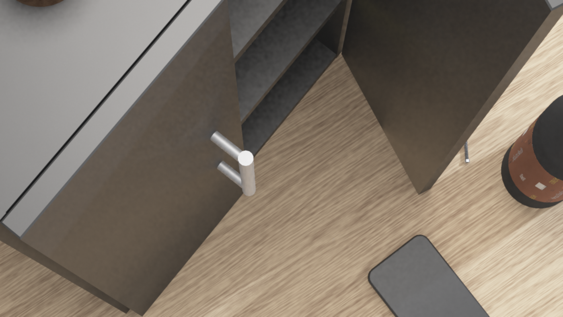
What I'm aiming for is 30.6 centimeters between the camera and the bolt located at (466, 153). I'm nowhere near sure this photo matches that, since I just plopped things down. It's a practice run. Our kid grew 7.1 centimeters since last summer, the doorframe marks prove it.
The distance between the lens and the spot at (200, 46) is 67 centimeters.
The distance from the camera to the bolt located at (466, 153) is 123.9 centimeters.
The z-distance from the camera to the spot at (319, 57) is 124.8 centimeters.
